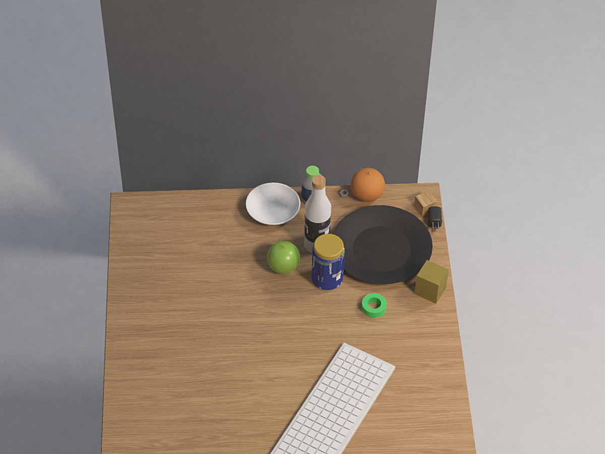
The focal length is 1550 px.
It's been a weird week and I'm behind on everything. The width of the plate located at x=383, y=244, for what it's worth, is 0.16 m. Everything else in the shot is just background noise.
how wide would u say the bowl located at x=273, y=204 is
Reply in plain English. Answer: 0.1 m wide.
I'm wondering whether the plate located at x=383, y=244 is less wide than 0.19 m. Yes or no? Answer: yes
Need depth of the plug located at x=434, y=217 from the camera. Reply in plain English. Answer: The camera is 2.79 m from the plug located at x=434, y=217.
